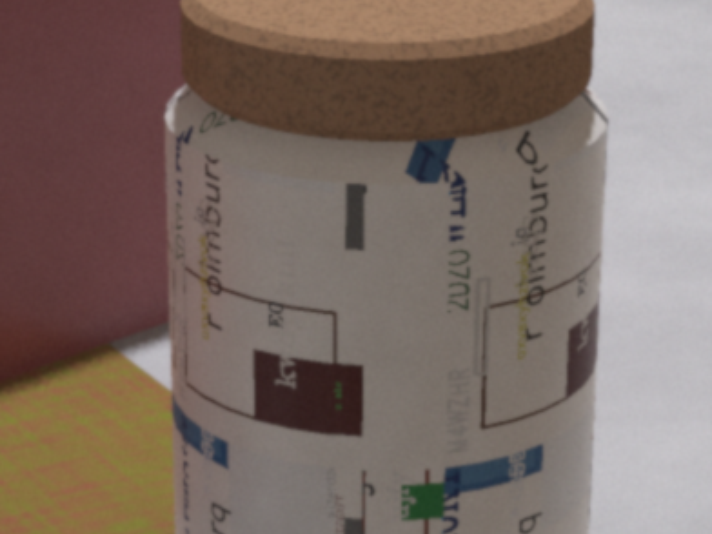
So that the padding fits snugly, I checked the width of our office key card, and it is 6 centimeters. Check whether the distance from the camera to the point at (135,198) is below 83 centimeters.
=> Yep.
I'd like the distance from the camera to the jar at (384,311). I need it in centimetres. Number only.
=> 40
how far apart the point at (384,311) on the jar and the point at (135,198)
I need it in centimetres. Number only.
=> 17
